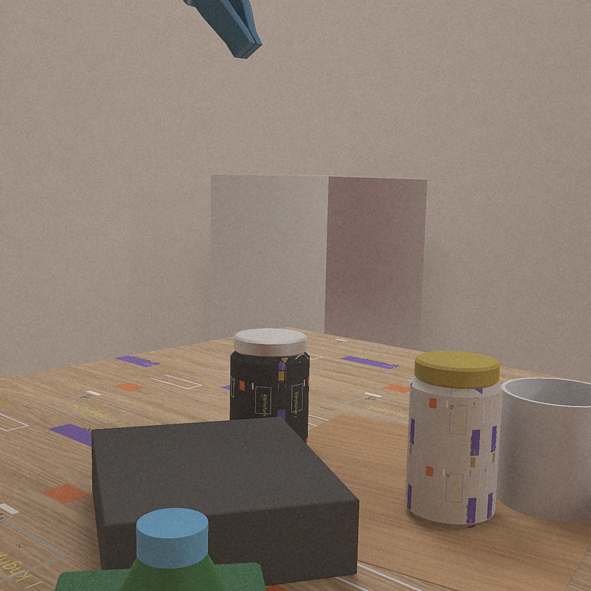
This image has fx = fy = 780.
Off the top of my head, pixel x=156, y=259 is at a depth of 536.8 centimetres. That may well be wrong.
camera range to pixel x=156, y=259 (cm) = 305.1
